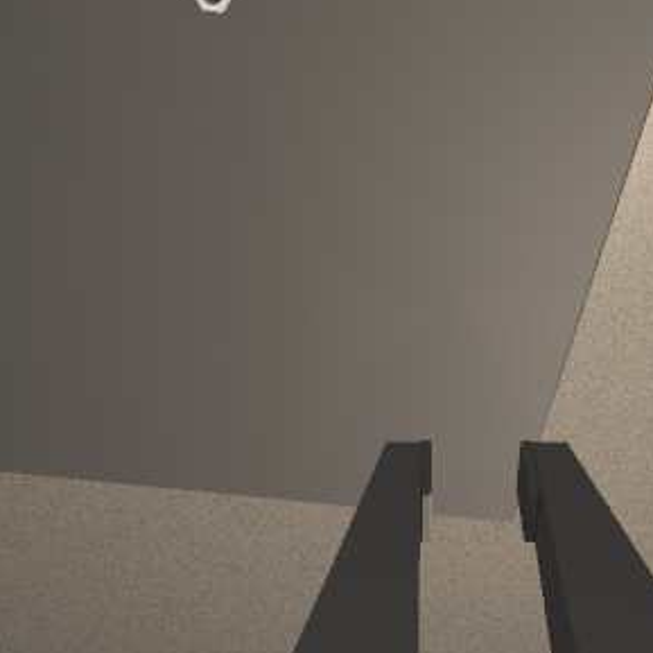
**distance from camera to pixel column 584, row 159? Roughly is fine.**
31 centimeters

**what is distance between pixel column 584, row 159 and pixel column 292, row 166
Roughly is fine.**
13 centimeters

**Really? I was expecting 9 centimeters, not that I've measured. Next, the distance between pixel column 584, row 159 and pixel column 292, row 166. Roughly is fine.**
13 centimeters

